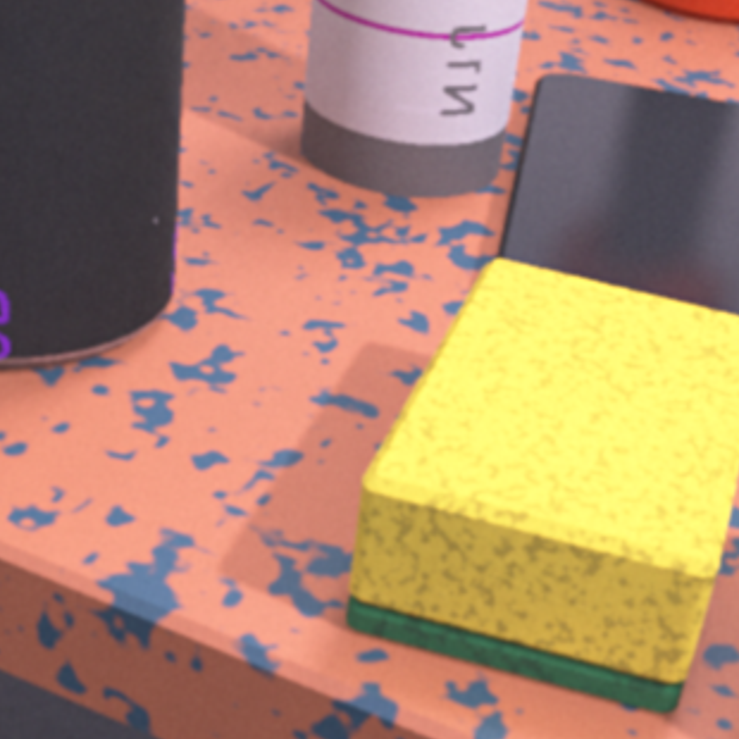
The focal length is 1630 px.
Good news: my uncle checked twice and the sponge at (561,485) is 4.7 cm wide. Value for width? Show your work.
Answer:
Physical span ≈ 4.7 cm (given)
Answer: 4.7 cm
